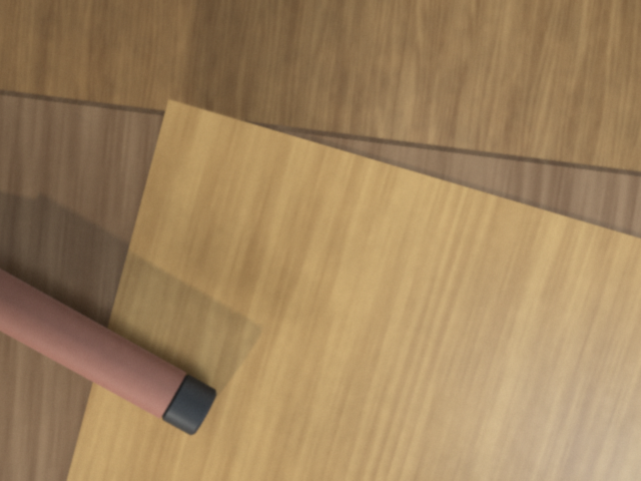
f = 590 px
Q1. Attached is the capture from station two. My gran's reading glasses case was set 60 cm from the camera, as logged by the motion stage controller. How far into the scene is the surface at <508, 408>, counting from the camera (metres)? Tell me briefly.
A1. The surface at <508, 408> is at a depth of 0.206 m.

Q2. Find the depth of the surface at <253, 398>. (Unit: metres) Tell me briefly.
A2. The camera is separated from the surface at <253, 398> by 0.2 m.

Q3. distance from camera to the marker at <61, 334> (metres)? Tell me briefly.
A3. The marker at <61, 334> sits 0.178 m from the camera.

